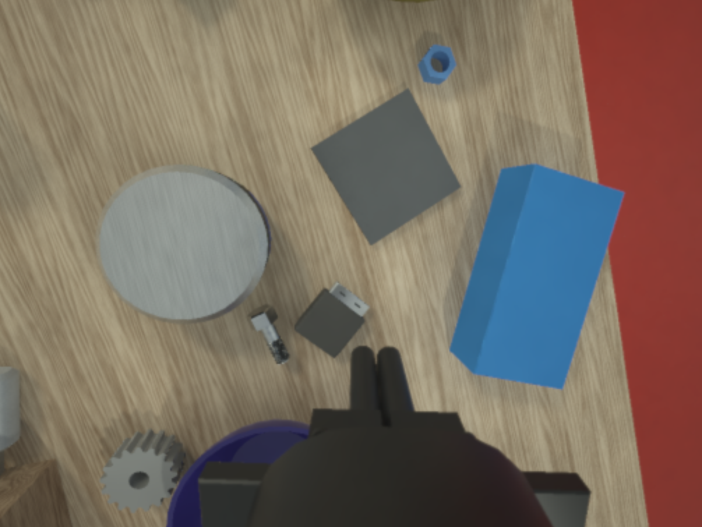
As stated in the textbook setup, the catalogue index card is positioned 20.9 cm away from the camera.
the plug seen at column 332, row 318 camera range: 21.4 cm
